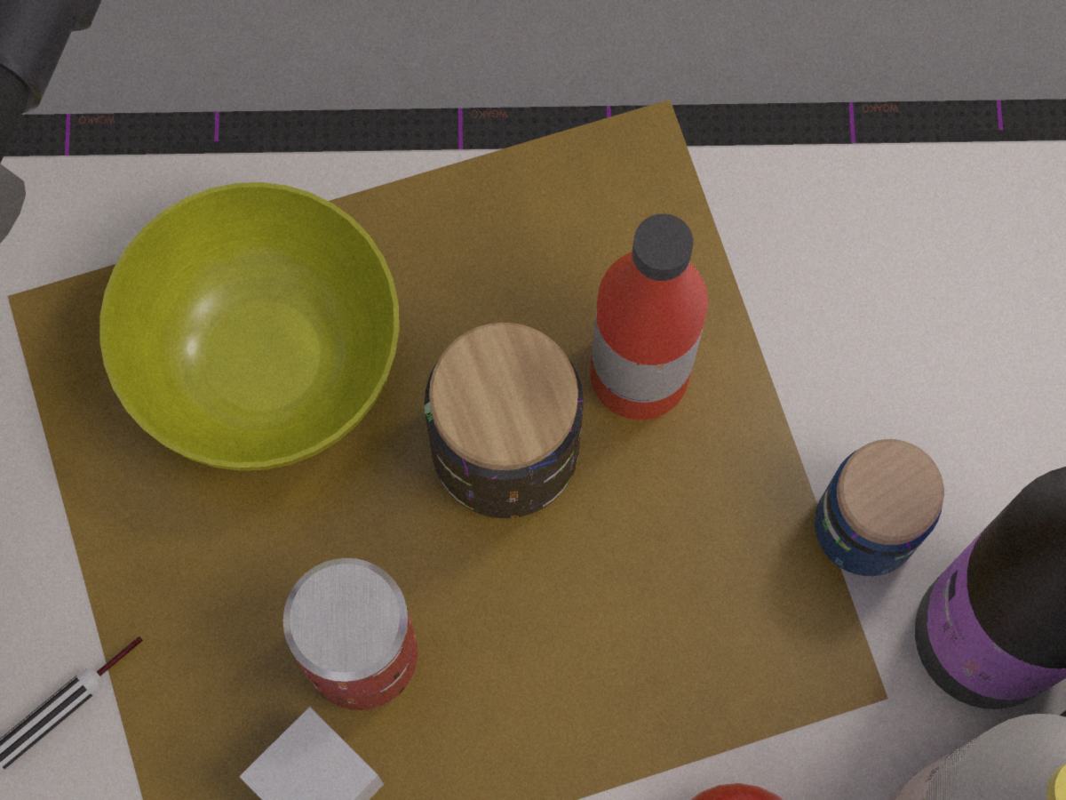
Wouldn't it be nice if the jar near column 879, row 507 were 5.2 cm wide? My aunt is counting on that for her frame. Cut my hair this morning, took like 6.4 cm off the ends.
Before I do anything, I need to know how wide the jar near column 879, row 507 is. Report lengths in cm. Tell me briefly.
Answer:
roughly 6 cm
